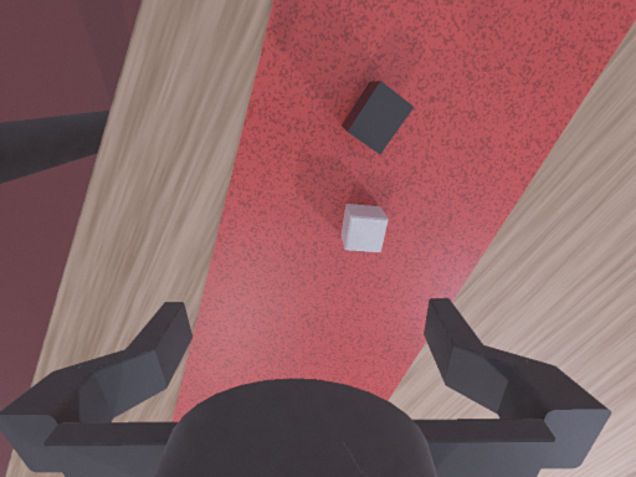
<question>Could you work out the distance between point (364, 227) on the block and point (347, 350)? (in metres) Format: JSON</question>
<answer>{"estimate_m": 0.15}</answer>
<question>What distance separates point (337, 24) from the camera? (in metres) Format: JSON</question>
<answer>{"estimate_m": 0.195}</answer>
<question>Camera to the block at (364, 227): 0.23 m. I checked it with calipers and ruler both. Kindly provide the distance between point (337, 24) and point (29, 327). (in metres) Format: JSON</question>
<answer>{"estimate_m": 1.652}</answer>
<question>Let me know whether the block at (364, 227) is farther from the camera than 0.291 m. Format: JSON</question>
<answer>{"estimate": false}</answer>
